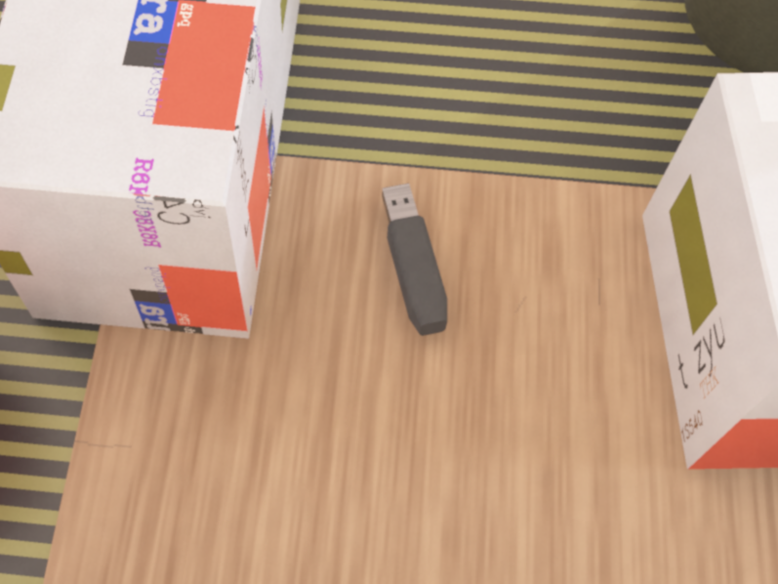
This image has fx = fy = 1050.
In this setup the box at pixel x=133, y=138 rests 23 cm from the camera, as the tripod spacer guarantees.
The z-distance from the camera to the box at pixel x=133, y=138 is 23 cm.
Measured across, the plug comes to 1.1 cm.
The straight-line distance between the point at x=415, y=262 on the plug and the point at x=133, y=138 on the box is 9 cm.
